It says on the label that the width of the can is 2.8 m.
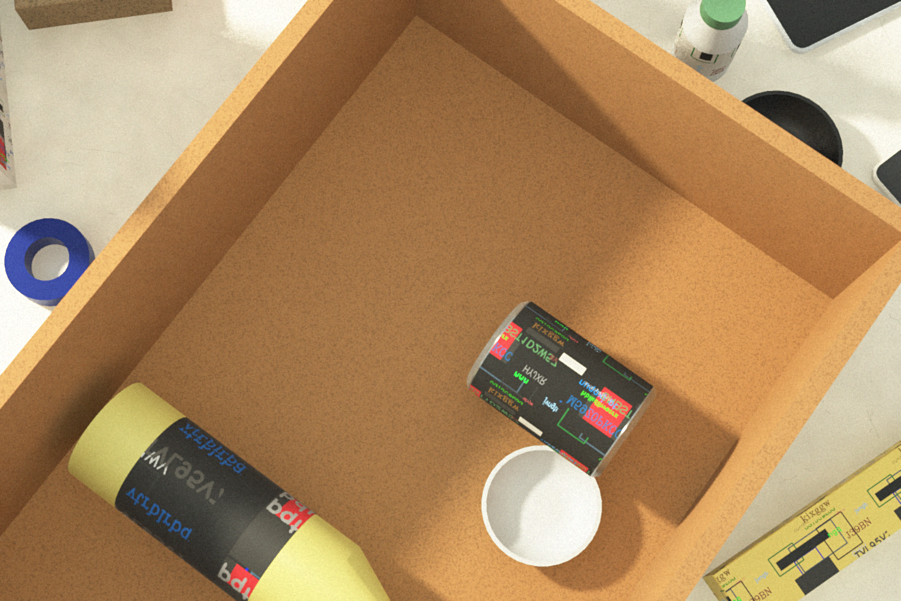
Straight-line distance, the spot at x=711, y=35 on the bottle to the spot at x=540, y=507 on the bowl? 13.8 inches.
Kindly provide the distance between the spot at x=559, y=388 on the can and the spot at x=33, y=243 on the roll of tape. 15.5 inches.
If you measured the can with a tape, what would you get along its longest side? 4.3 inches.
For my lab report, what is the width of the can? Roughly 2.8 inches. The 2.8 m figure must have the wrong number or unit.
